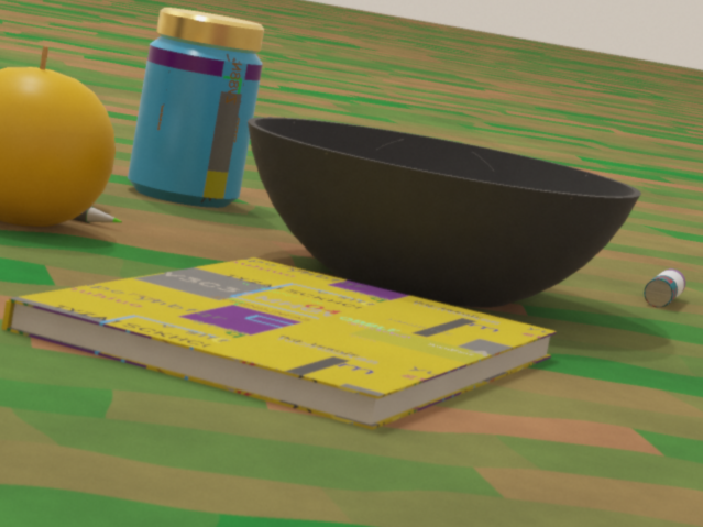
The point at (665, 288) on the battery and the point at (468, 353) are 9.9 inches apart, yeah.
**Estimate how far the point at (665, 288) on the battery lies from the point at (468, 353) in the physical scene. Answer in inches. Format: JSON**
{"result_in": 9.9}

